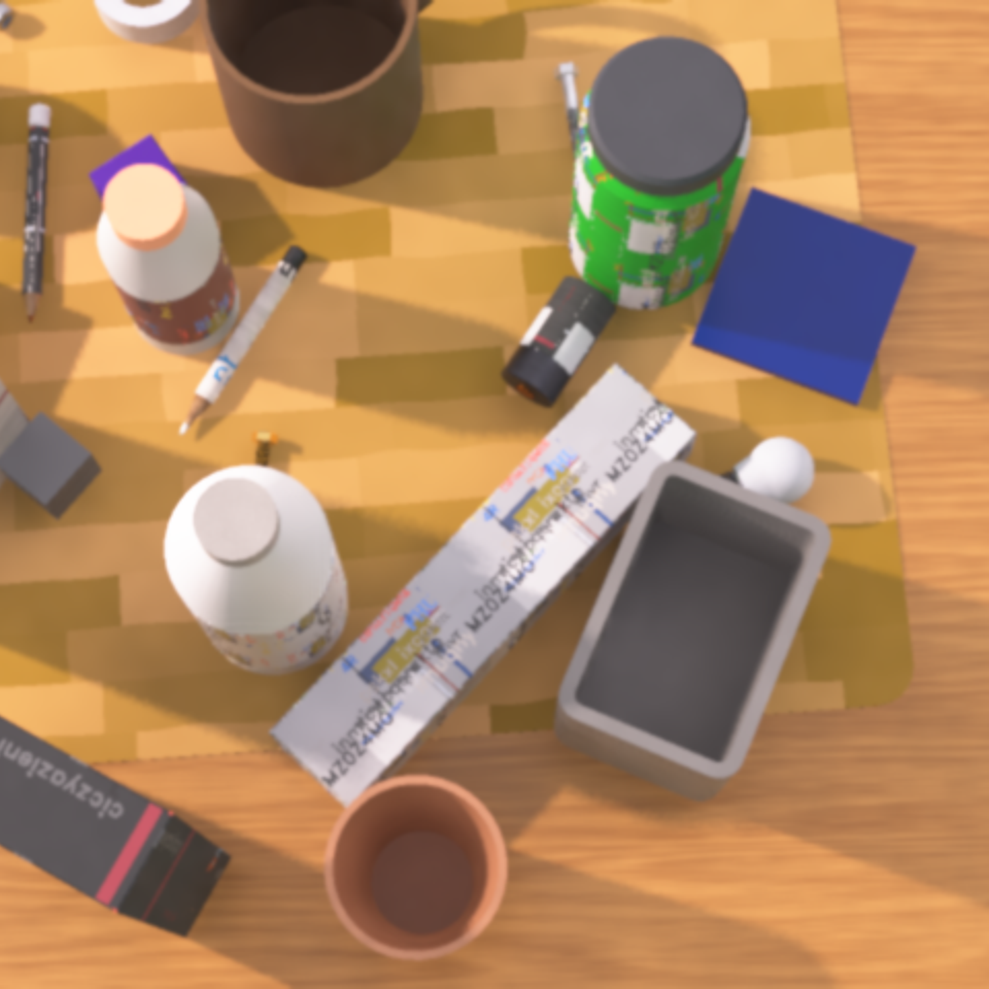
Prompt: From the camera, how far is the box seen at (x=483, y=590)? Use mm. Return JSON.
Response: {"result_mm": 938}

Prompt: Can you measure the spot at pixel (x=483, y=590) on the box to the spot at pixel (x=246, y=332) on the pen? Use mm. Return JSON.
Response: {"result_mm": 156}

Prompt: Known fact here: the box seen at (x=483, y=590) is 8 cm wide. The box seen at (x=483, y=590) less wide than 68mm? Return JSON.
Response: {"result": false}

